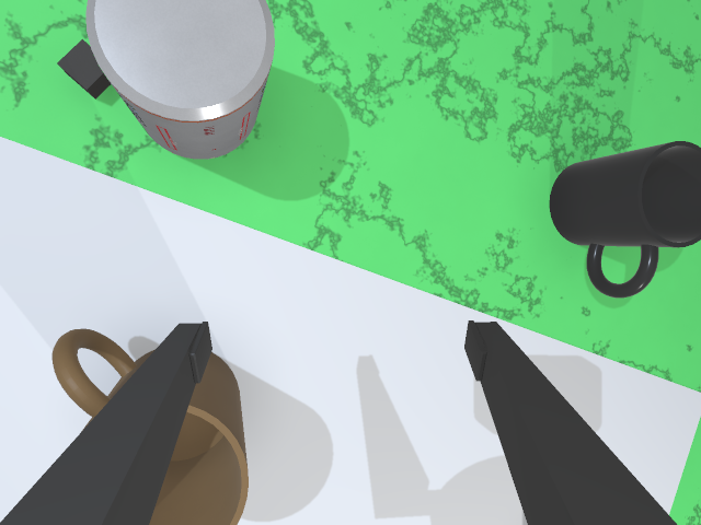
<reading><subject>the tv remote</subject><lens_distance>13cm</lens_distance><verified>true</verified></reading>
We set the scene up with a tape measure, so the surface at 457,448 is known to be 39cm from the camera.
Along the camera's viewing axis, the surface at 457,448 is 39cm out.
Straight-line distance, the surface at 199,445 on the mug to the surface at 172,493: 5cm.
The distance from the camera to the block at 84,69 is 29cm.
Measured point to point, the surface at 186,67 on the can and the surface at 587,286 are 36cm apart.
